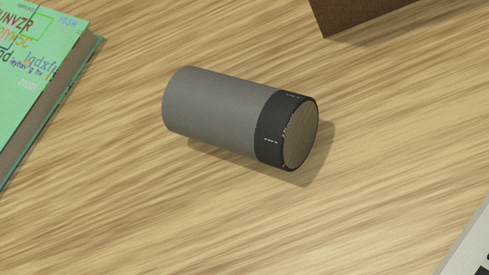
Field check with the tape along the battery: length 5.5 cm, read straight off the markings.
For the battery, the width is 2.5 cm.
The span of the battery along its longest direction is 5.5 cm.
